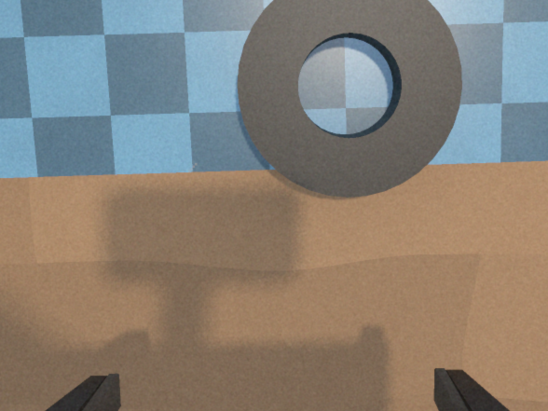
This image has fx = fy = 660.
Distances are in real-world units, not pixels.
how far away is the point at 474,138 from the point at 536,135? ~2.1 cm
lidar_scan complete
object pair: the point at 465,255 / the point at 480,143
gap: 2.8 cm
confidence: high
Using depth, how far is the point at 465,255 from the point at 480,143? 2.8 cm
